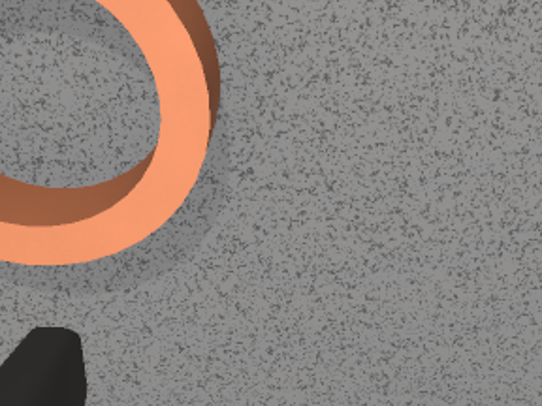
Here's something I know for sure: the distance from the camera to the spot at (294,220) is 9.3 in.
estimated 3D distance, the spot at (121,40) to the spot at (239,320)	3.5 in
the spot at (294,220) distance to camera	9.3 in
